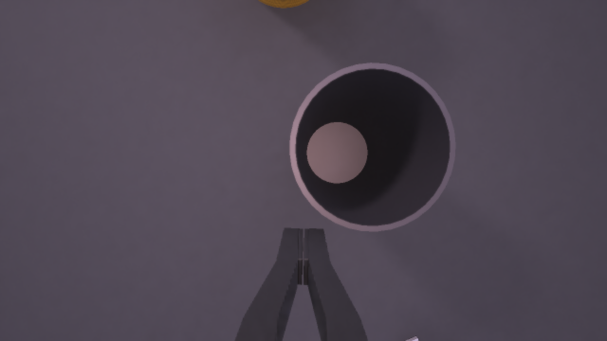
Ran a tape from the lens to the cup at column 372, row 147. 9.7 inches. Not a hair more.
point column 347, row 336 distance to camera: 4.1 inches
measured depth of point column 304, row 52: 10.1 inches
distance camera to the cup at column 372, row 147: 9.7 inches
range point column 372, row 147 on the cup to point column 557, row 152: 7.3 inches
